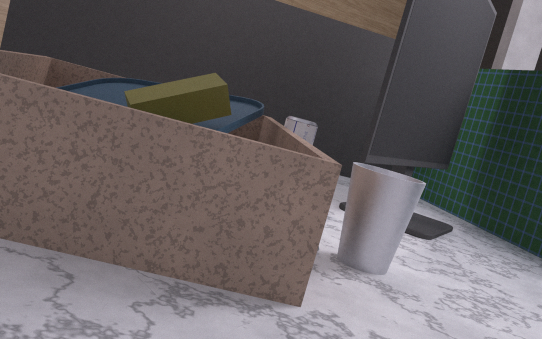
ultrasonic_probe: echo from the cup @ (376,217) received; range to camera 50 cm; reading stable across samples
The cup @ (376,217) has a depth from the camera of 50 cm.
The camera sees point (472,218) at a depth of 106 cm.
